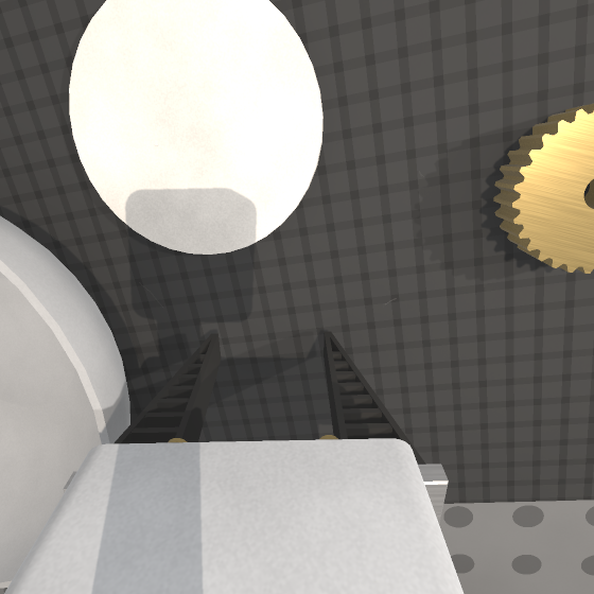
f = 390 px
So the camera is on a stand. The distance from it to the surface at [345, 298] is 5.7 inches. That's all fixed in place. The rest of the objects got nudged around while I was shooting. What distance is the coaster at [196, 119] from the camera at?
5 inches
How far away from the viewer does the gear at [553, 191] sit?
4.3 inches
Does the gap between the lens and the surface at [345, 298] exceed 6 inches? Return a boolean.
false
